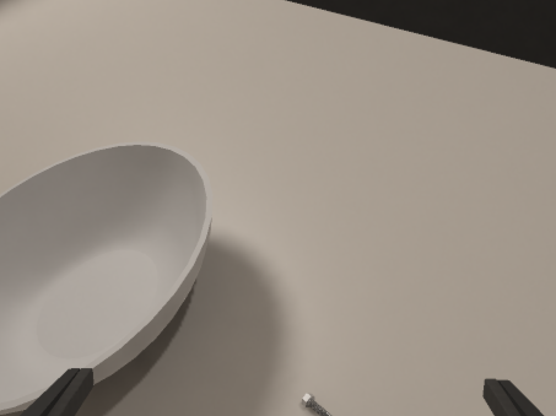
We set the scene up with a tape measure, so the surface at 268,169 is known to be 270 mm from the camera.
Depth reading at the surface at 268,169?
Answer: 270 mm
